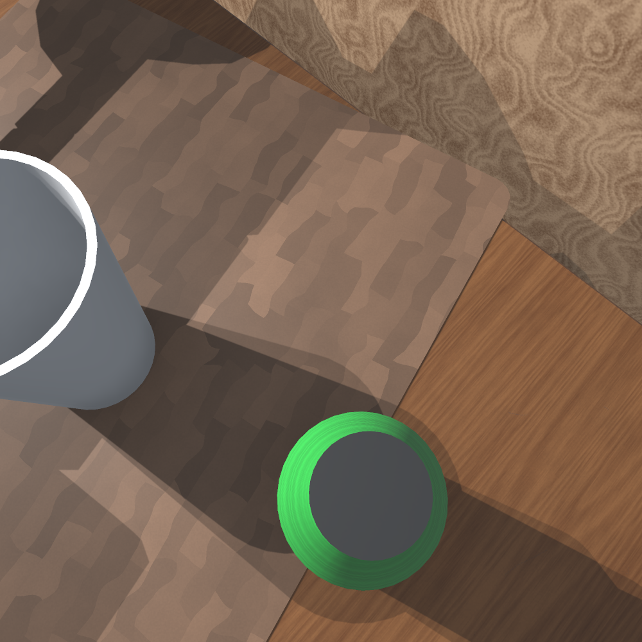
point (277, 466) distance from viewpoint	240 mm
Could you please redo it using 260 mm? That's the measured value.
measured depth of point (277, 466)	260 mm
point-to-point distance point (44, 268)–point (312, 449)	157 mm
